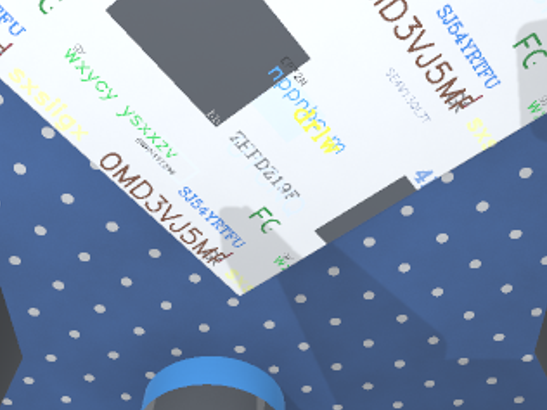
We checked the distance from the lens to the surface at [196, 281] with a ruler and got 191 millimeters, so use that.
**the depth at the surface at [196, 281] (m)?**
0.191m.

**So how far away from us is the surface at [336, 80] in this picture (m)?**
0.126m.

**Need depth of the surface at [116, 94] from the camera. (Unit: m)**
0.129m.

